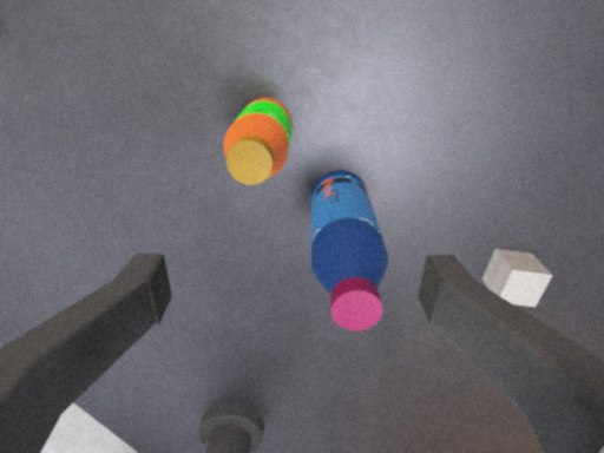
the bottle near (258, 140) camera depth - 9.7 inches
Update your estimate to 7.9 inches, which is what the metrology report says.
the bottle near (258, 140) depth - 7.9 inches
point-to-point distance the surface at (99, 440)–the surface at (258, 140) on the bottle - 19.5 inches
